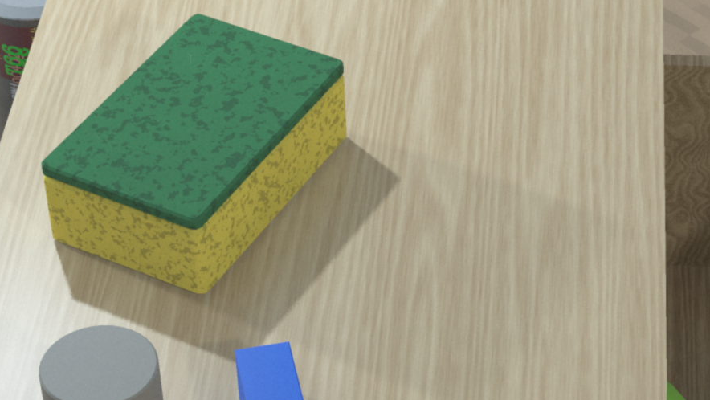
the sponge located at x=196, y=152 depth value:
90.5 cm
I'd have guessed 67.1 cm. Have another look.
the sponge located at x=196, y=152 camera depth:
90.5 cm
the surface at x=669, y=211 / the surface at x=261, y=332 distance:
30.4 cm
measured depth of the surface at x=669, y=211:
112.1 cm
